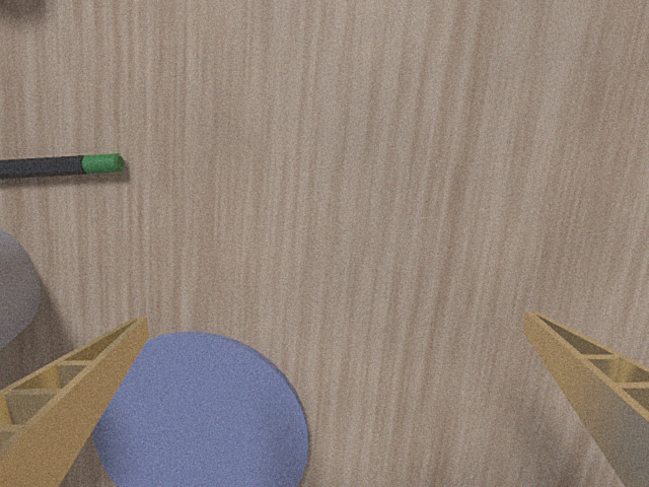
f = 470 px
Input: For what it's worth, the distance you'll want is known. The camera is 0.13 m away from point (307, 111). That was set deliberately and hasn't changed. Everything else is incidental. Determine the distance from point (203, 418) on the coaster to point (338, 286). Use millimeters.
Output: approximately 62mm
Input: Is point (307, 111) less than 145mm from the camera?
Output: yes
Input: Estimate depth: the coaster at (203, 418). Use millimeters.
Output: approximately 151mm
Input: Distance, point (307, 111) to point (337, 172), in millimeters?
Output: approximately 19mm
